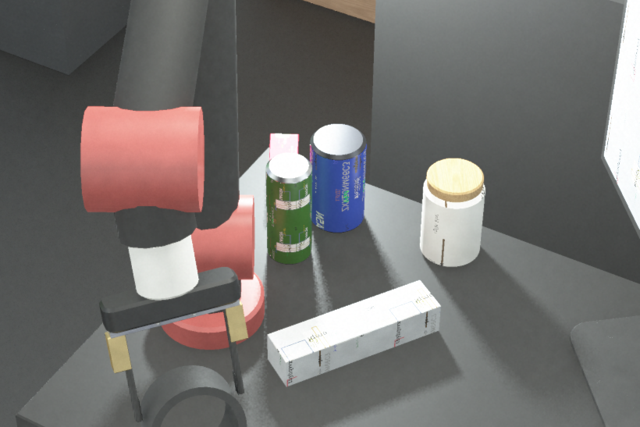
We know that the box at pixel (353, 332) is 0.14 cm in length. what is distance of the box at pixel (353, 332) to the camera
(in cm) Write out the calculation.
0.14 cm can't be right, so I'll go by the picture.
Physical size: about 19.8 cm
Edge pixels: (271, 362), (436, 301)
Size in the image = sqrt((436 - 271)^2 + (362 - 301)^2) = 176 px
Focal length: about 1640 px
Depth = focal length * physical size / size in the image = 1640 * 19.8 / 176 = 184.5 cm
